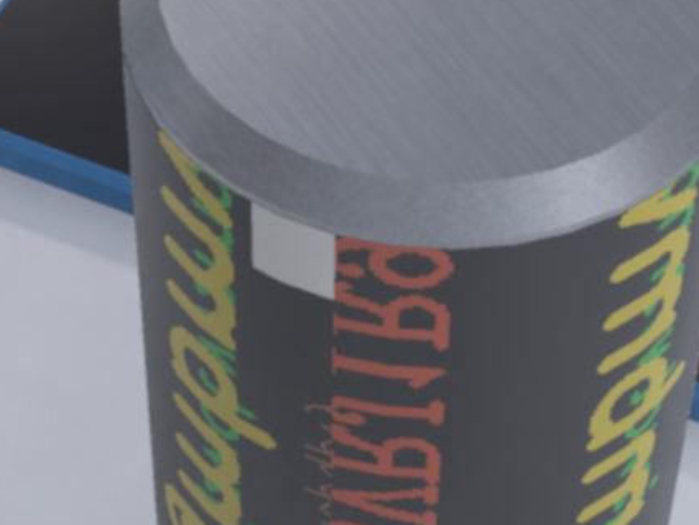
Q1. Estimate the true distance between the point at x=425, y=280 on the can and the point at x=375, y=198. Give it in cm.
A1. 1

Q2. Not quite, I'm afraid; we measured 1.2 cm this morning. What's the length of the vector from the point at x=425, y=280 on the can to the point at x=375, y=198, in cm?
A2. 1.2

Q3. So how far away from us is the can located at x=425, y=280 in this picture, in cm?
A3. 30.8

